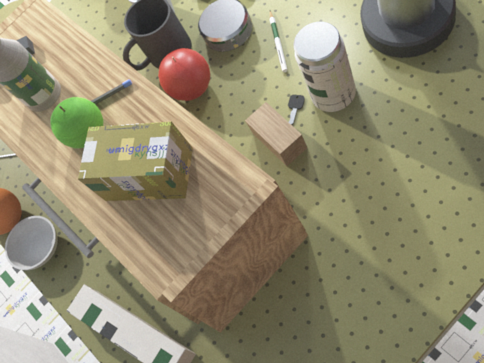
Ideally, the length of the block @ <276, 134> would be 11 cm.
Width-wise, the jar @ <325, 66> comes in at 6.5 cm.
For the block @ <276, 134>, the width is 4.7 cm.
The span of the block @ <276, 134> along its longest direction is 9 cm.
